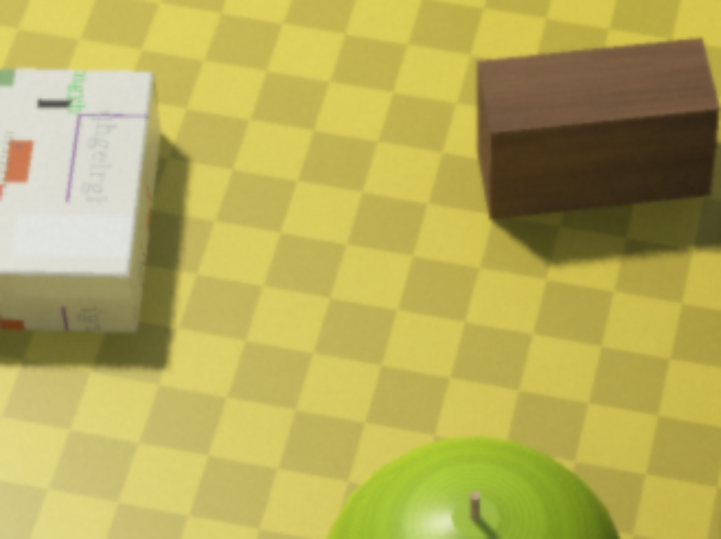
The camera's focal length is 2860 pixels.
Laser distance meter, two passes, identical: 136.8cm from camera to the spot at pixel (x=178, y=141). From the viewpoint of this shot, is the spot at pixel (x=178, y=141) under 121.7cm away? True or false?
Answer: False.
